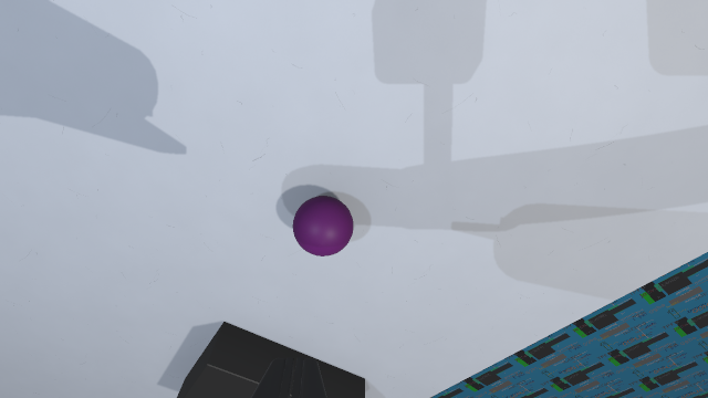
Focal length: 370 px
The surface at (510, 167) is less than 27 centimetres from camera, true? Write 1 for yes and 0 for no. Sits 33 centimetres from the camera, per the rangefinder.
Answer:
0
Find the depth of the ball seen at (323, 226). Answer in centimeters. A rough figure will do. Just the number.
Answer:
31
